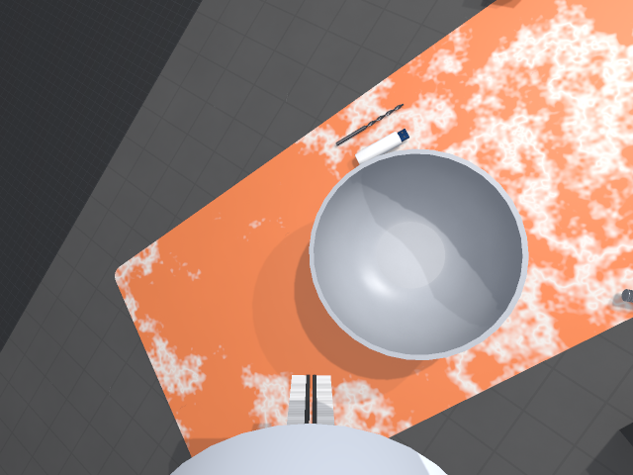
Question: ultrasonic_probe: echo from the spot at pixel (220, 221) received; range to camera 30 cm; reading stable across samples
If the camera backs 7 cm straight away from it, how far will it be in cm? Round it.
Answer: 37

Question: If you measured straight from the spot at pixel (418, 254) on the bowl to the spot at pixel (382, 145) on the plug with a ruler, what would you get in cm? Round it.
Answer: 9

